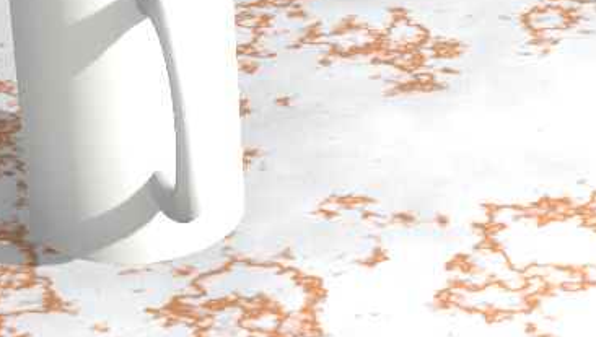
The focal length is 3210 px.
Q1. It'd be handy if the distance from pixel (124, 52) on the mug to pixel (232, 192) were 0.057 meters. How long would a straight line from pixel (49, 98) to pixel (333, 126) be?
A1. 0.123 meters

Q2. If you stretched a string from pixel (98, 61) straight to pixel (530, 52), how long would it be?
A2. 0.197 meters

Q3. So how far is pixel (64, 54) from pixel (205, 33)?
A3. 0.042 meters

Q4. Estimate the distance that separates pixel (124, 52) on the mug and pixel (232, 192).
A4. 0.067 meters

